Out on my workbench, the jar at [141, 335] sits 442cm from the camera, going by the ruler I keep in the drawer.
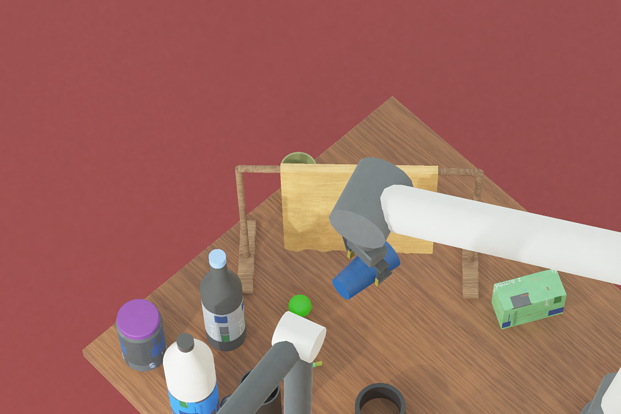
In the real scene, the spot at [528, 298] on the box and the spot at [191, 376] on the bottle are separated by 82cm, point to point.
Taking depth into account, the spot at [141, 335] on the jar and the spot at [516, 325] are 87cm apart.
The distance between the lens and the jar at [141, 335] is 442cm.
